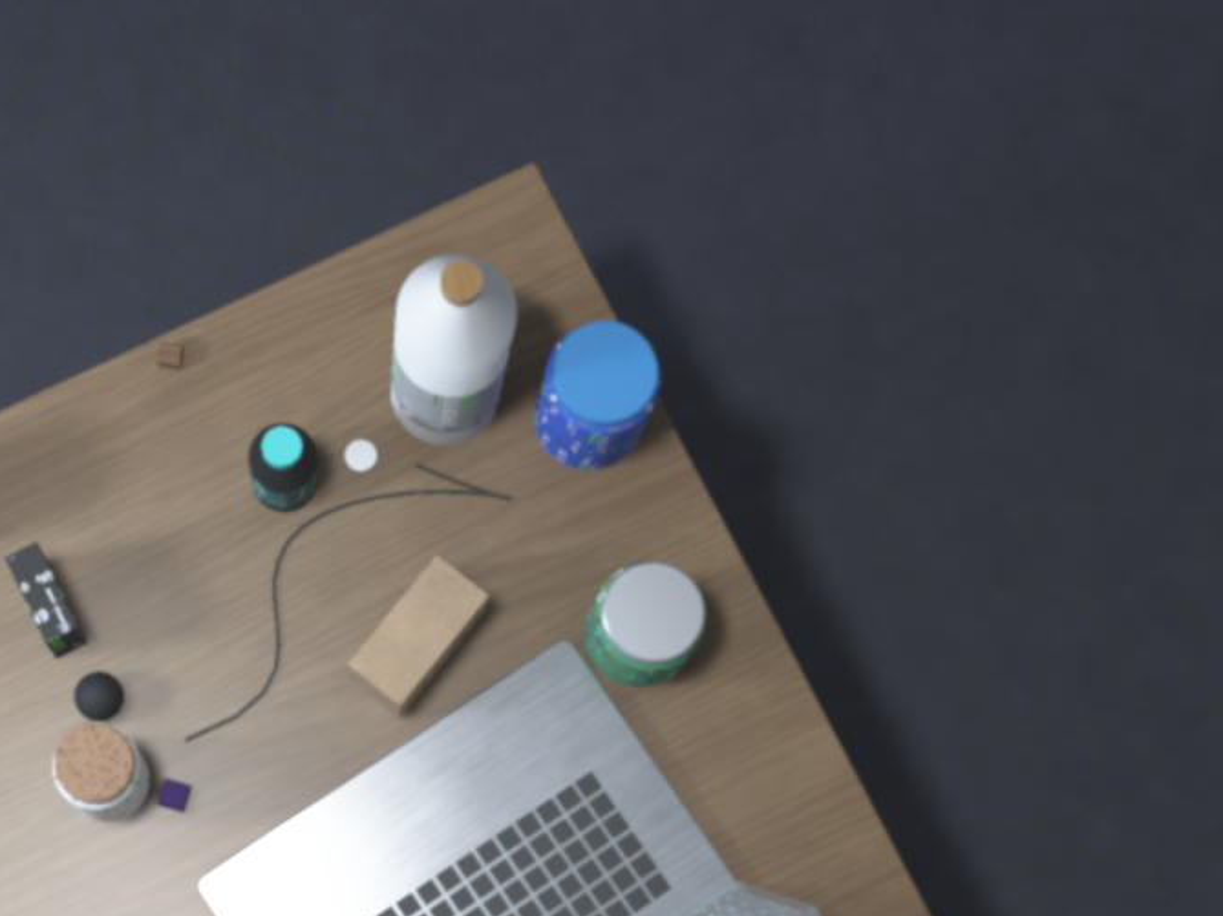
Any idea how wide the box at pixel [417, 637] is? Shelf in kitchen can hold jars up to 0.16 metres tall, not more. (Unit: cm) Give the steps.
Depth ≈ 205.3 cm
Edges: (390, 614), (444, 657)
Span in pixels = √((444 - 390)² + (657 - 614)²) = 69 px
Focal length ≈ 2650 px
Real span = depth · span in pixels / focal length = 205.3 · 69 / 2650 = 5.3 cm
